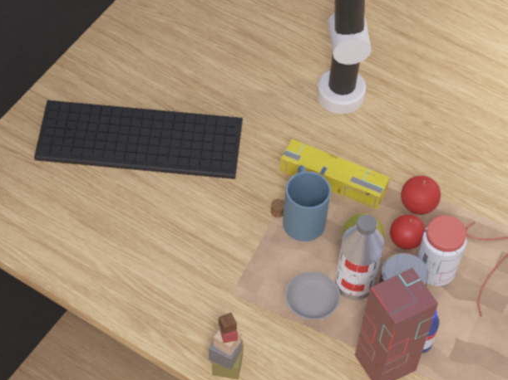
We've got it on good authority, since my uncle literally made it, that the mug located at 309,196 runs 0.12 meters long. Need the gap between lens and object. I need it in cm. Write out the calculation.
Physical size = 12.0 cm (your figure)
Endpoints: (300, 241), (311, 172)
Apparent size = √((311 − 300)² + (241 − 172)²) = 70 px
Focal length ≈ 1260 px
Distance from the camera = focal length × physical size / apparent size = 1260 × 12.0 / 70 = 216.0 cm
